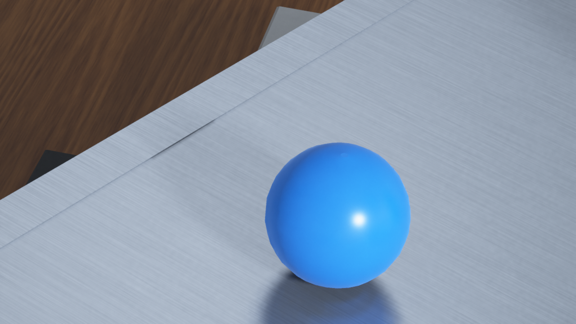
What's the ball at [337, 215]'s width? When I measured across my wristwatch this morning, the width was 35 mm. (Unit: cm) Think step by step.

Distance from the camera ≈ 64.7 cm
Edge pixels: (283, 166), (391, 263)
Span in pixels = sqrt((391 - 283)^2 + (263 - 166)^2) = 145 px
Focal length ≈ 2230 px
Real span = distance from the camera * span in pixels / focal length = 64.7 * 145 / 2230 = 4.2 cm
